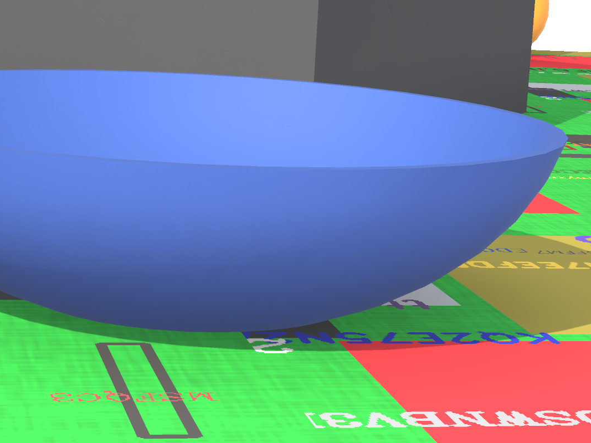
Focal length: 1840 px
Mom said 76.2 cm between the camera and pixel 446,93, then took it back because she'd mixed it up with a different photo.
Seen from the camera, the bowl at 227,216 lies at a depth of 37.1 cm.
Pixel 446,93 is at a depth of 77.1 cm.
